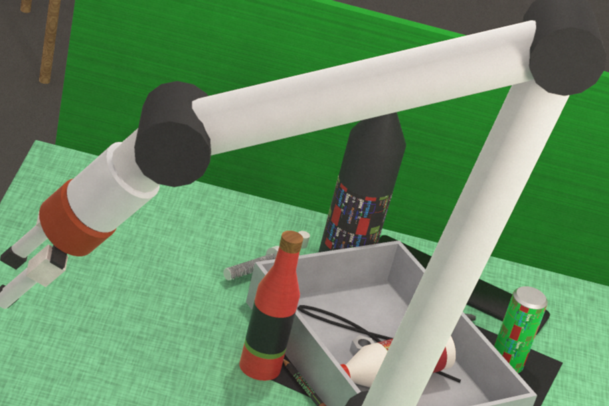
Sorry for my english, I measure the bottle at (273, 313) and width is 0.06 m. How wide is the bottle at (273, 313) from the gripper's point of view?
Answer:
0.06 m
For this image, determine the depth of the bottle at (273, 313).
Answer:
2.23 m
